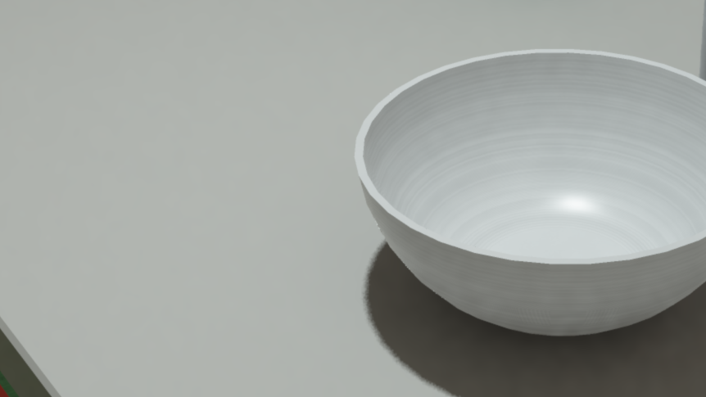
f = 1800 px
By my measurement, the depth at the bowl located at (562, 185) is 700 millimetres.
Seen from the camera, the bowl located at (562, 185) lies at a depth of 700 millimetres.
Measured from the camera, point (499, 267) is 583 millimetres away.
